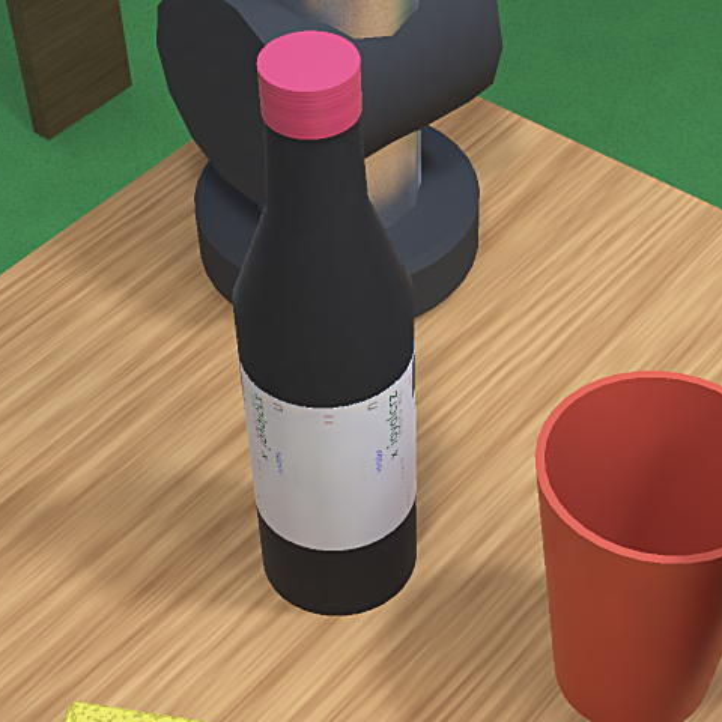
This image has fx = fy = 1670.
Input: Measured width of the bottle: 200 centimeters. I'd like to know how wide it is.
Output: That 200 centimeters doesn't fit this picture. I'd estimate 5.8 centimeters.
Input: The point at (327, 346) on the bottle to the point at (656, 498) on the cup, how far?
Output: Approx. 14 centimeters
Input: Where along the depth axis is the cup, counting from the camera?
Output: Approx. 59 centimeters
